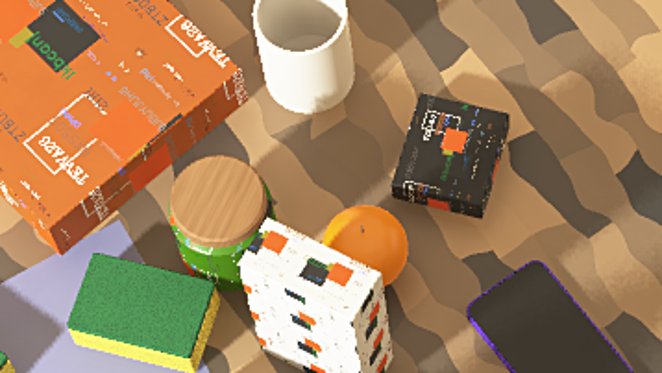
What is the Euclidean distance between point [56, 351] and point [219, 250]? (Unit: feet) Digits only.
0.5
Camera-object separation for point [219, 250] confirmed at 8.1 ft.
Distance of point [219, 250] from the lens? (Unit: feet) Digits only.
8.1
